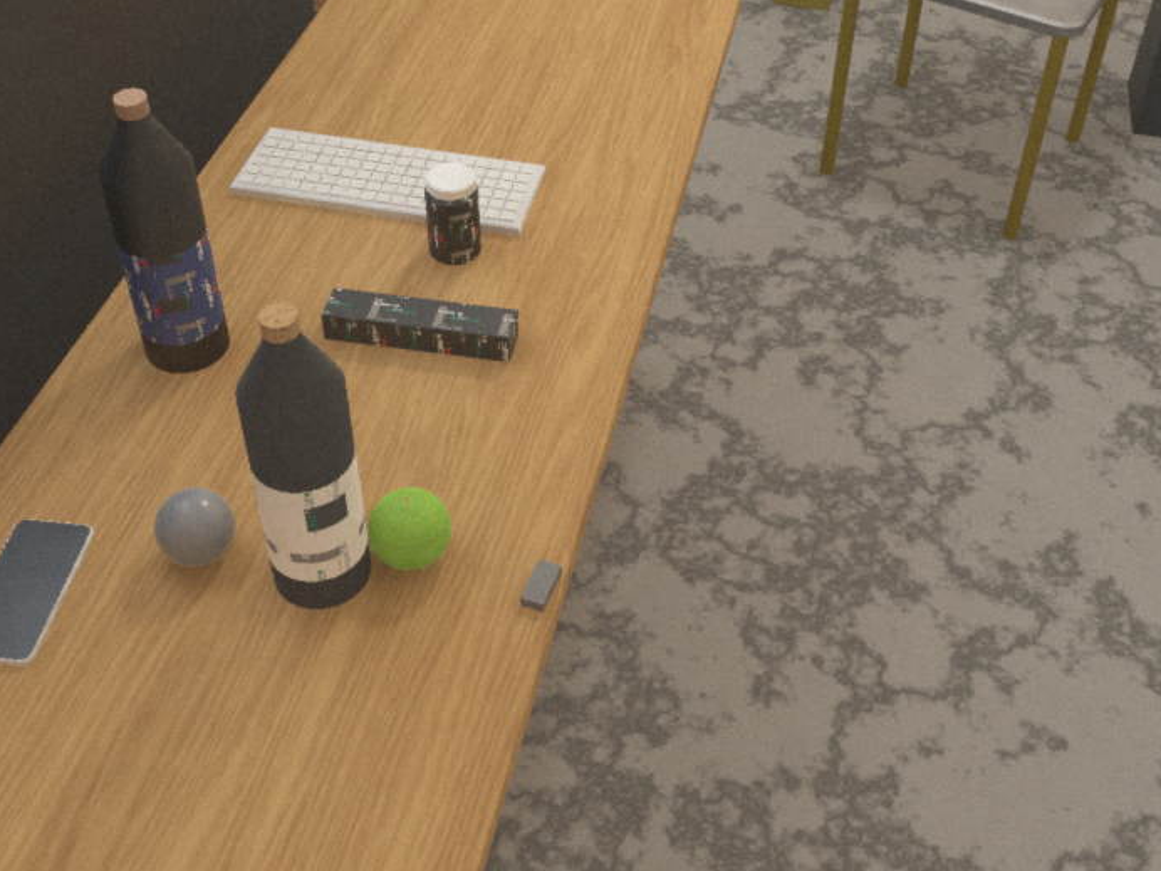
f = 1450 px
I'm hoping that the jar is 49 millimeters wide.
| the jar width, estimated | 57 millimeters |
